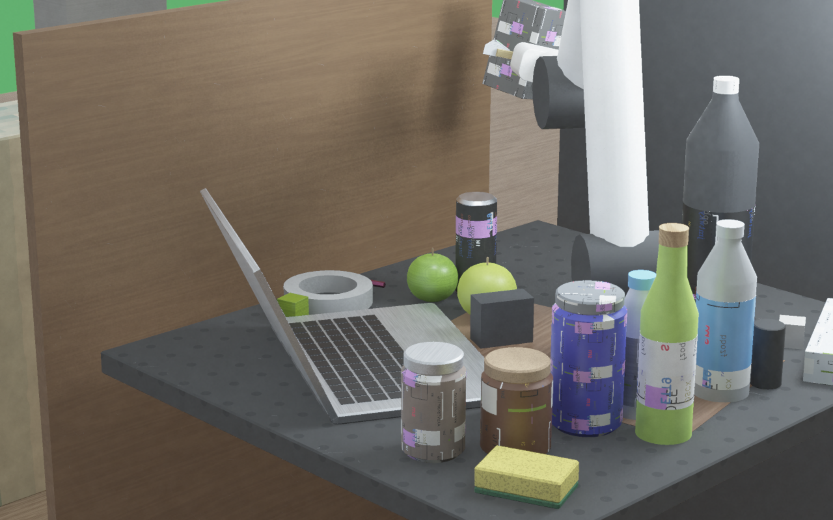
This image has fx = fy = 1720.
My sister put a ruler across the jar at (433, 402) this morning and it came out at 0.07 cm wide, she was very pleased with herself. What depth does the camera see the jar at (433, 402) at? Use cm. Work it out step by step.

0.07 cm can't be right, so I'll go by the picture.
Actual size ≈ 6.6 cm
Edges: (401, 402), (465, 402)
Size in pixels = 465 - 401 = 64 px
Distance from the camera = focal length · actual size / size in pixels = 1720 · 6.6 / 64 = 177.4 cm
